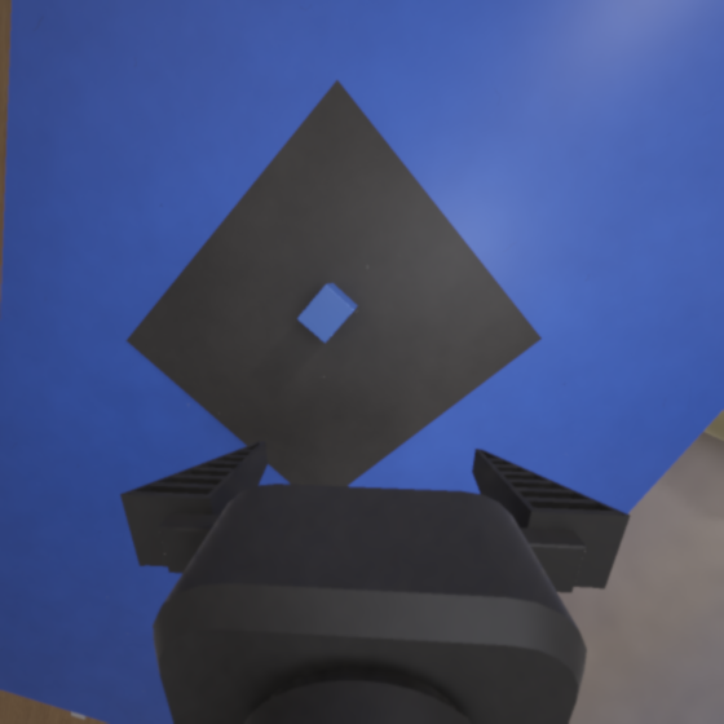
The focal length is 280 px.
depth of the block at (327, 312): 21.4 centimeters
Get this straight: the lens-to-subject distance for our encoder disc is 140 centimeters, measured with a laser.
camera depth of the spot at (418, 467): 29.6 centimeters
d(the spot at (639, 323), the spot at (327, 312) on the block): 26.6 centimeters
